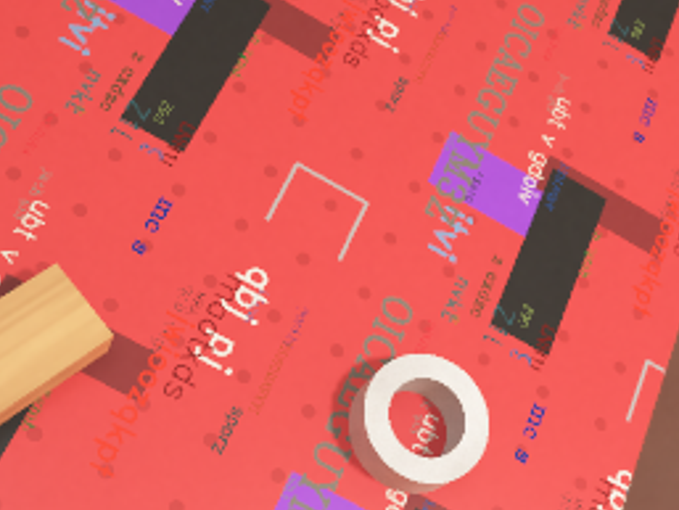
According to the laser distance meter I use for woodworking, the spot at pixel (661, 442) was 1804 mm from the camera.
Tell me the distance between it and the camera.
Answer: 1804 mm
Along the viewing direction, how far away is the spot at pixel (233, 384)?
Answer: 602 mm
